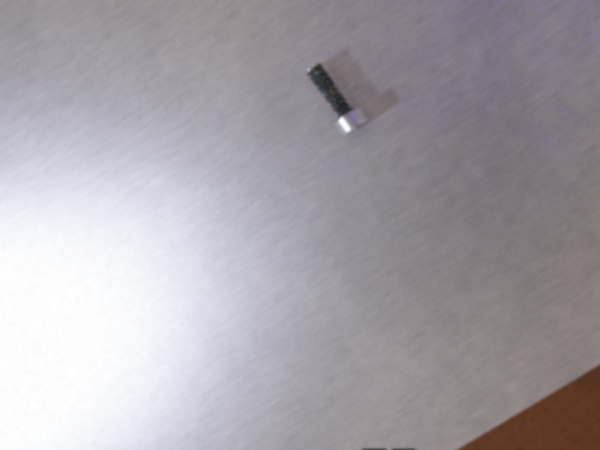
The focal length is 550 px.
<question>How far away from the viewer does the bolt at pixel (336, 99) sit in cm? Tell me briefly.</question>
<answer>It's roughly 28.2 centimeters from the lens.</answer>
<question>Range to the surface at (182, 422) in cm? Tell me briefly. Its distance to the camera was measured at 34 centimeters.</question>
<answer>The camera is 34 centimeters from the surface at (182, 422).</answer>
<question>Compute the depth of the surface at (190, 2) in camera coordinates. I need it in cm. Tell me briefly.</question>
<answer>Depth: 29.8 centimeters.</answer>
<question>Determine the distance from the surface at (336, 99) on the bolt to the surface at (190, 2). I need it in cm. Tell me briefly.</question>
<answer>It comes to 9.3 centimeters.</answer>
